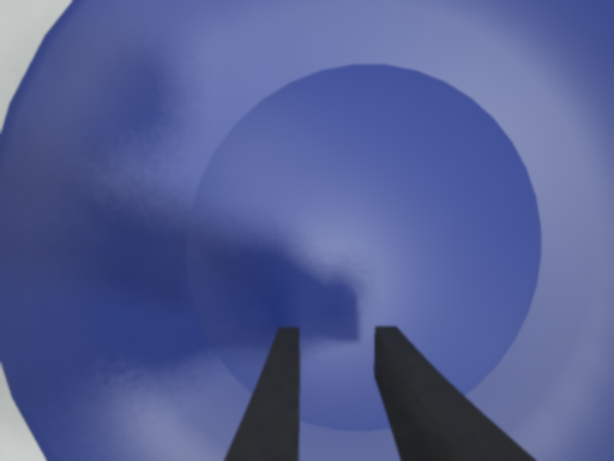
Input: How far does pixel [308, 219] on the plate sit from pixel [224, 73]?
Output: 2.2 inches
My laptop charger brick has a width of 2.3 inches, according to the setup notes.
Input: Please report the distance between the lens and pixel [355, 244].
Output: 5.3 inches
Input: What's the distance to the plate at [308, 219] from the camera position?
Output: 5.1 inches
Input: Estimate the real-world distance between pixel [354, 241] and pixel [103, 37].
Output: 3.9 inches
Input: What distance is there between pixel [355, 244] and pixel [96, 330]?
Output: 3.5 inches
